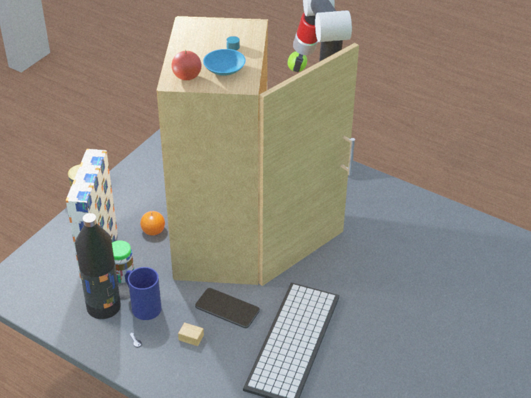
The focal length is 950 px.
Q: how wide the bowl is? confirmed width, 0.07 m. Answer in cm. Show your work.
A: Real size = 7.0 cm, as given
Answer: 7.0 cm
